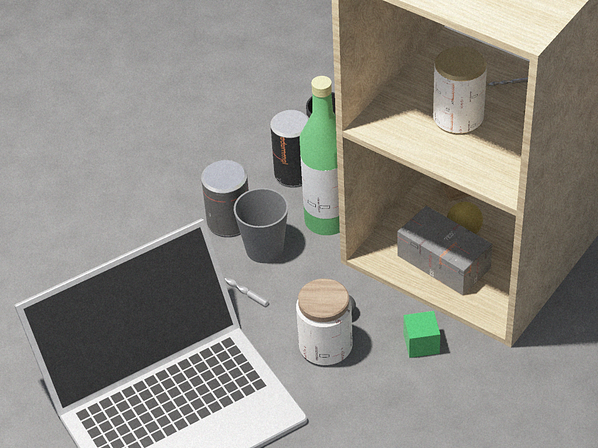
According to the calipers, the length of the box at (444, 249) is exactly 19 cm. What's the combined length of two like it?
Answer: 38 cm.
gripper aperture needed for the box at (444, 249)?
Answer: 12 cm.
